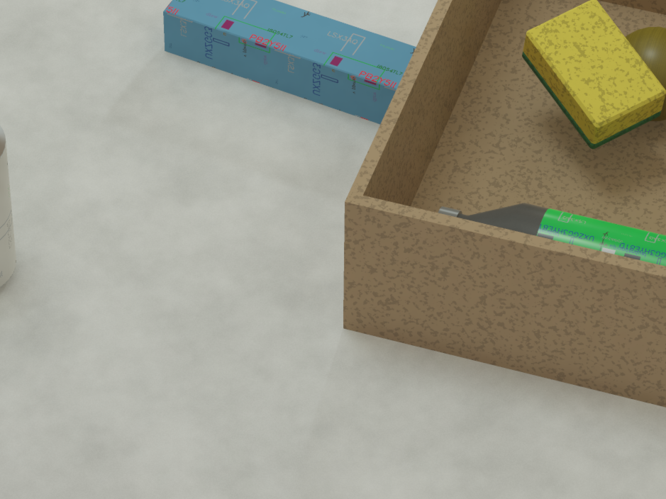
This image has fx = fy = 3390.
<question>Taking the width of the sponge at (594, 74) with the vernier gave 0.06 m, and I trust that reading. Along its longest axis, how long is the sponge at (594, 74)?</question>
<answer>about 0.09 m</answer>
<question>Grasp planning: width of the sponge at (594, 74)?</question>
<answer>0.06 m</answer>
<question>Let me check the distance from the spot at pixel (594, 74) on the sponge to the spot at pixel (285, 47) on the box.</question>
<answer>about 0.21 m</answer>
